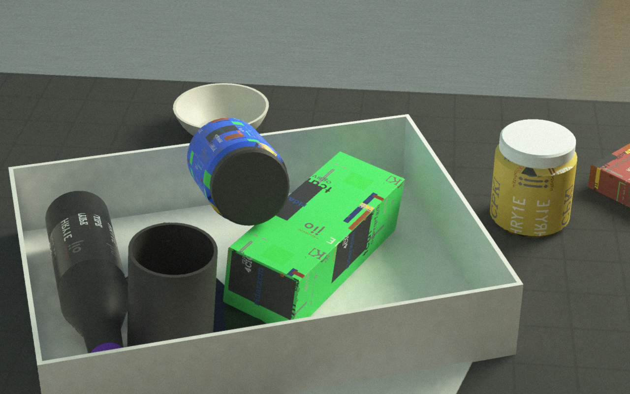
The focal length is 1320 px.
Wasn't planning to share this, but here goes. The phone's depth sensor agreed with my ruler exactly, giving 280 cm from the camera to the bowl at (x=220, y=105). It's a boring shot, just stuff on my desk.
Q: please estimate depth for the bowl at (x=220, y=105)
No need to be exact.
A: 280 cm
